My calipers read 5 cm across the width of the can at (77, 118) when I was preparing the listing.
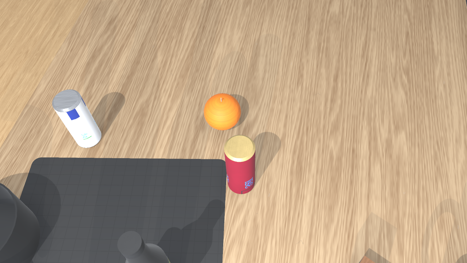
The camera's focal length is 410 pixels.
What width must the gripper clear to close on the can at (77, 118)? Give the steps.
Actual size ≈ 5.0 cm (your figure)
There's nothing to calculate: the width is 5.0 cm.
